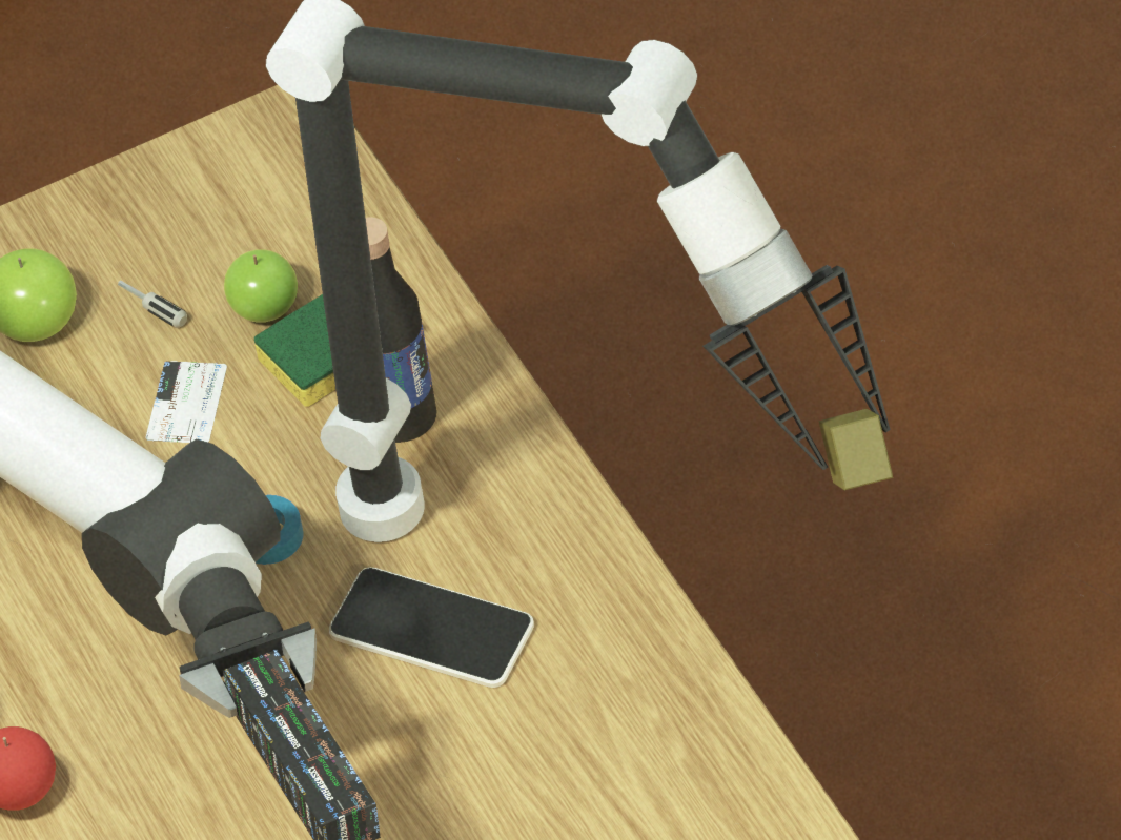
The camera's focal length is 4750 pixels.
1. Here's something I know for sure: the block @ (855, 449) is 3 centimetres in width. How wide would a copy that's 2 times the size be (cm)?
6 centimetres
